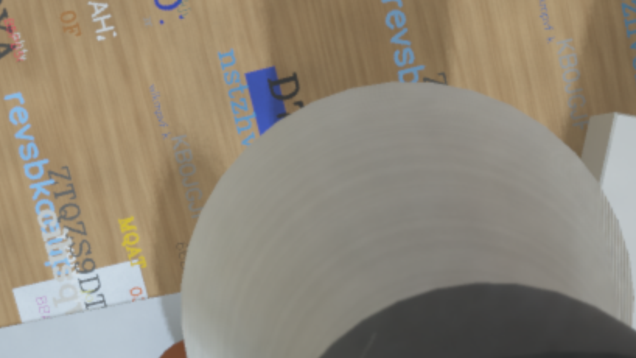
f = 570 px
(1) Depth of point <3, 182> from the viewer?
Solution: About 0.227 m.
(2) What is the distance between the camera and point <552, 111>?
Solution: I'd say 0.219 m.
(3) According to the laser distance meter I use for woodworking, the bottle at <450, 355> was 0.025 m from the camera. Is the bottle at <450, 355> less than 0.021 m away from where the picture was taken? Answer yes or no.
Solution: No.
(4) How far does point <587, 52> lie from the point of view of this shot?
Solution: Depth: 0.215 m.
